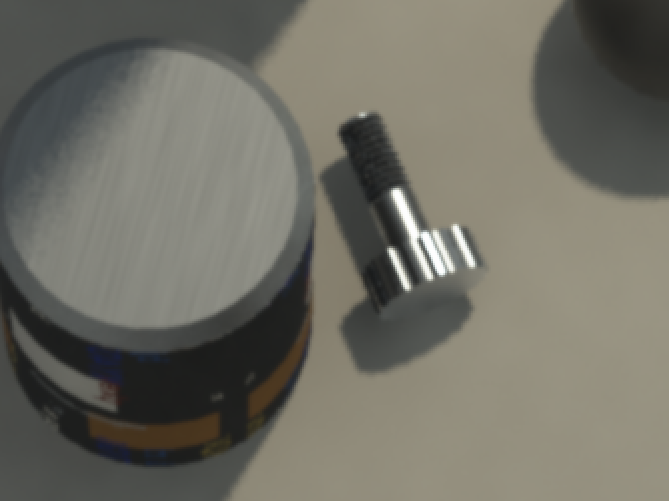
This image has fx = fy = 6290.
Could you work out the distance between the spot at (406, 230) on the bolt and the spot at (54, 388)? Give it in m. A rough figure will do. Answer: About 0.1 m
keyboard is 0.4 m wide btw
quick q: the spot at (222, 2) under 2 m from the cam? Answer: Yes
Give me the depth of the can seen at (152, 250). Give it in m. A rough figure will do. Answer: About 1.4 m
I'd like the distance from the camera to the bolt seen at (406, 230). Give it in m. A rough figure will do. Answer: About 1.5 m
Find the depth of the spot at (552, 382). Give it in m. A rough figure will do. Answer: About 1.5 m
